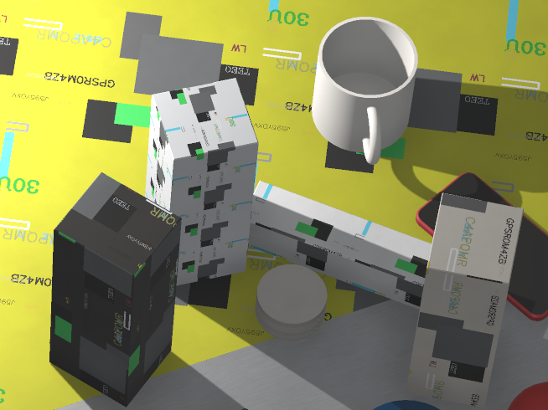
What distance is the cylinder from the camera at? About 3.6 m
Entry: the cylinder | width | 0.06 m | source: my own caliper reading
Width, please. 0.06 m
